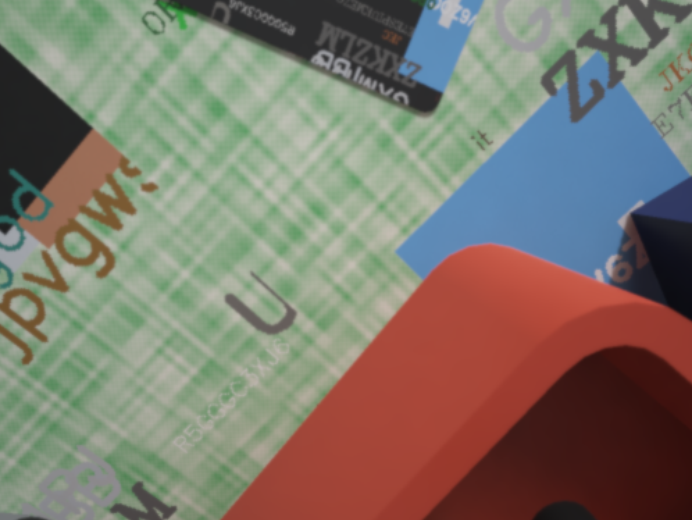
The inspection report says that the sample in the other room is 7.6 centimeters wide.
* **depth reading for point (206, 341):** 13.2 centimeters
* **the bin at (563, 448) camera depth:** 15 centimeters
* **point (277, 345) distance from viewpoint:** 13.5 centimeters
